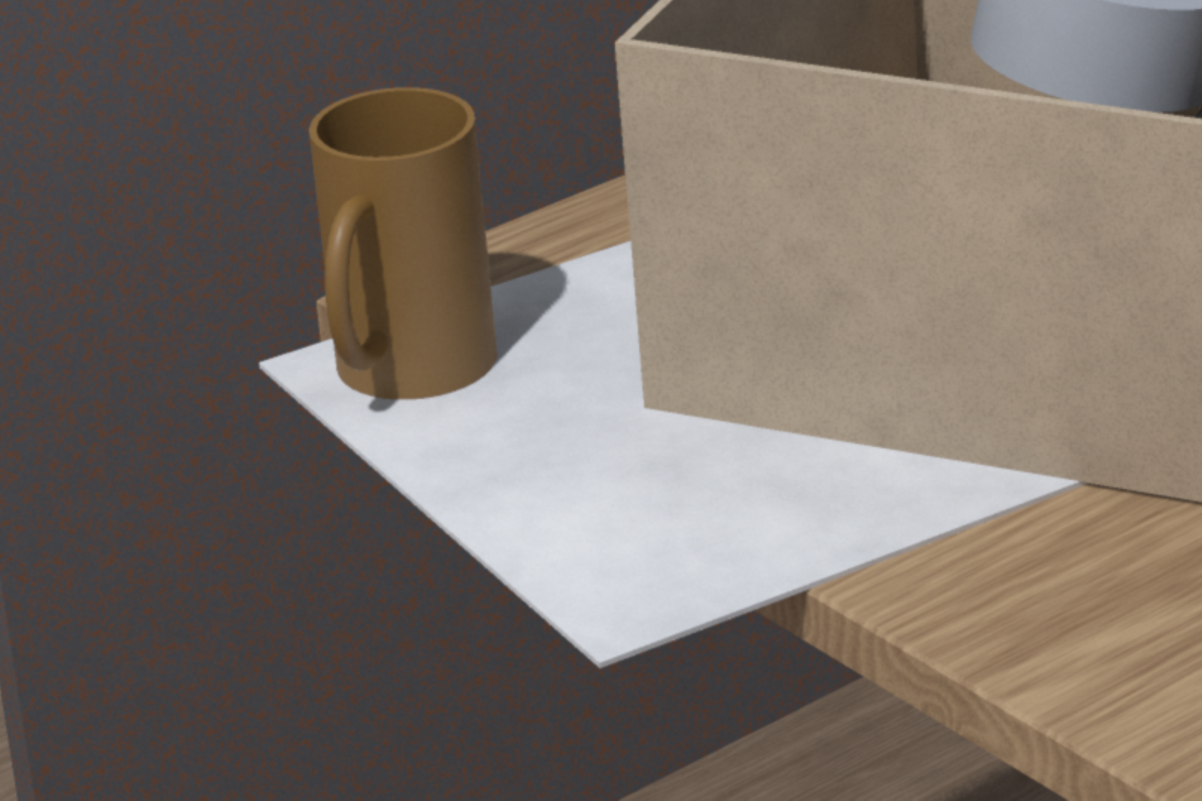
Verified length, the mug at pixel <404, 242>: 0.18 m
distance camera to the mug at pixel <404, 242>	2.63 m
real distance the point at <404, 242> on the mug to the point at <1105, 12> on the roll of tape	0.43 m
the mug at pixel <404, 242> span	0.18 m
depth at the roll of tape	2.7 m
